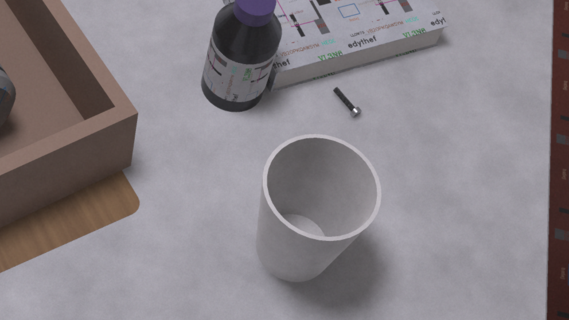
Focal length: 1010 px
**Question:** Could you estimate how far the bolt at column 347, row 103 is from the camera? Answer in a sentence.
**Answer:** The range from the camera to the bolt at column 347, row 103 is 0.839 meters.

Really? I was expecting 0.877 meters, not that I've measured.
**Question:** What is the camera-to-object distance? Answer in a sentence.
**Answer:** The z-distance from the camera to the bolt at column 347, row 103 is 0.839 meters.

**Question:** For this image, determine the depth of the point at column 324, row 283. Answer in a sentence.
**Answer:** The camera depth at the point at column 324, row 283 is 0.758 meters.

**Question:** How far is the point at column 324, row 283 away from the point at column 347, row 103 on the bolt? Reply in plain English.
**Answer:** Straight-line distance, the point at column 347, row 103 on the bolt to the point at column 324, row 283: 0.162 meters.

